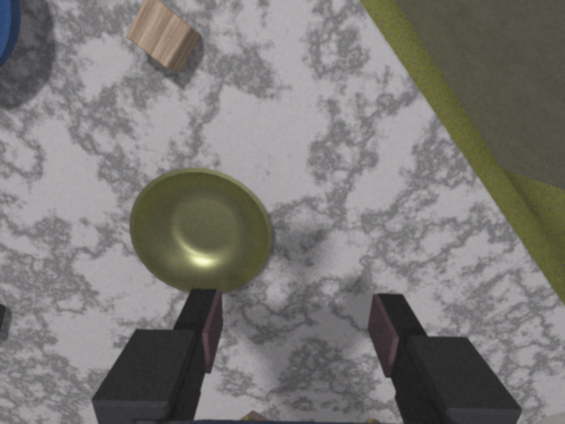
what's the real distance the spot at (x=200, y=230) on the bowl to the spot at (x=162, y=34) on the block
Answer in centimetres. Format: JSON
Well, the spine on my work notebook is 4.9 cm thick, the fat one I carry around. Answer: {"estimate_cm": 13.2}
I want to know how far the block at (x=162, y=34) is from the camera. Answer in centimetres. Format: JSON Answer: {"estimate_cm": 16.4}
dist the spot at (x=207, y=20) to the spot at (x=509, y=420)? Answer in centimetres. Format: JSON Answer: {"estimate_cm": 23.3}
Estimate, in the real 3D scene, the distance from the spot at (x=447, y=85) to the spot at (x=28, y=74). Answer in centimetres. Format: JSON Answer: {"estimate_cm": 104}
